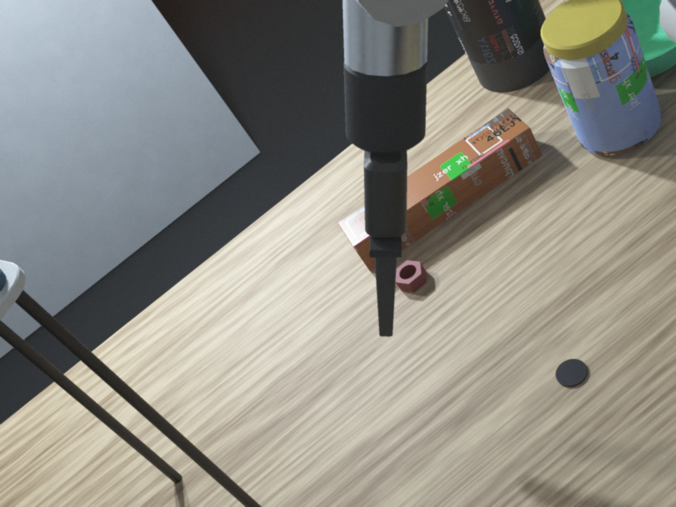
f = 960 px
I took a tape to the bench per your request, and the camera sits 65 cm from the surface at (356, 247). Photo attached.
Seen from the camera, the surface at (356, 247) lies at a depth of 65 cm.
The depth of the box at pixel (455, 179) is 64.7 cm.
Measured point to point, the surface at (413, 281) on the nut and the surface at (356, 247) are 4.8 cm apart.
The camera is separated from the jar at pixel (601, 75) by 57.9 cm.
